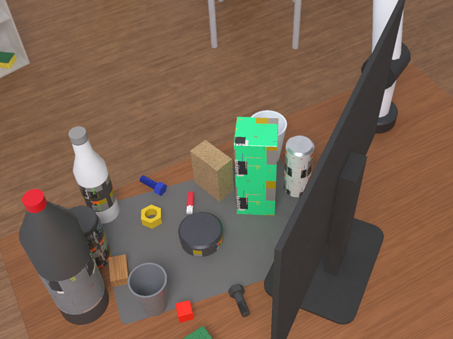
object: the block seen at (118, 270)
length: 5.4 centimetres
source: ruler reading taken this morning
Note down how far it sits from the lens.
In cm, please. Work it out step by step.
Real span ≈ 5.4 cm (given)
Endpoints: (117, 256), (120, 285)
Span in pixels = sqrt((120 - 117)^2 + (285 - 256)^2) = 29 px
Focal length ≈ 570 px
Depth = focal length * real span / span in pixels = 570 * 5.4 / 29 = 106.1 cm
